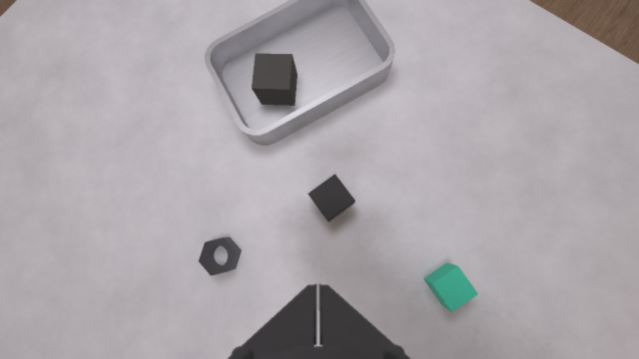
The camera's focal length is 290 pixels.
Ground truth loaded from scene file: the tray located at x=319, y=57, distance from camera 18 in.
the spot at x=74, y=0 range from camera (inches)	20.1
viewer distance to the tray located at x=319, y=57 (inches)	18
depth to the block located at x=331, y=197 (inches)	14.8
